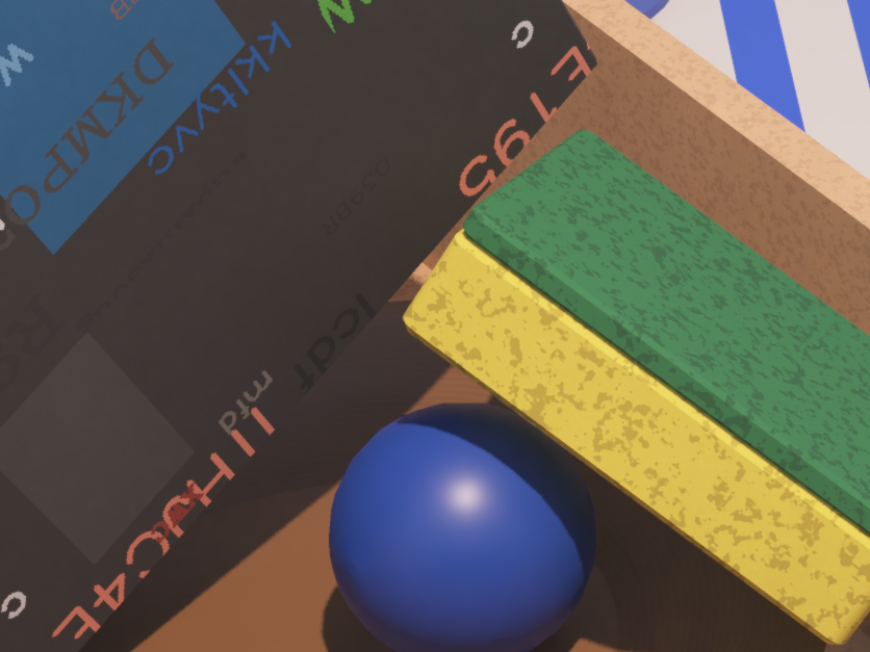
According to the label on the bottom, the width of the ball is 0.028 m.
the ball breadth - 0.028 m
